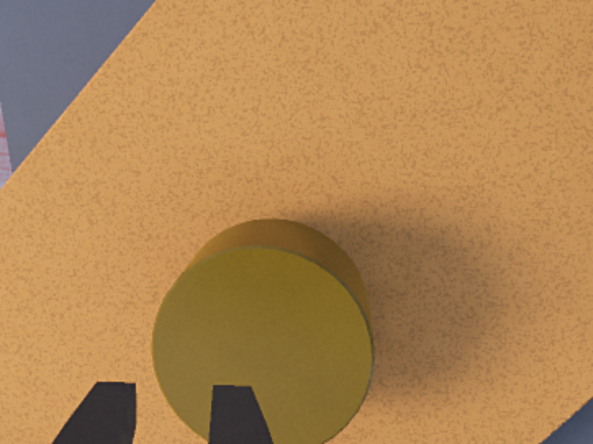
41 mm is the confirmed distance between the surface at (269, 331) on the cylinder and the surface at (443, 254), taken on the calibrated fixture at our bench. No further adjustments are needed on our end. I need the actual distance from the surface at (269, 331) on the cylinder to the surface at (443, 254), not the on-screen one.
Using the given value, 41 mm.
